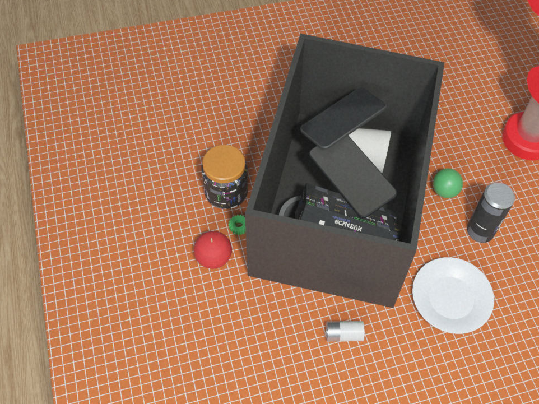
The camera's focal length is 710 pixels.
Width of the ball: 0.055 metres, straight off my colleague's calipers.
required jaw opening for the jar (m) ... 0.078
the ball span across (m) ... 0.055
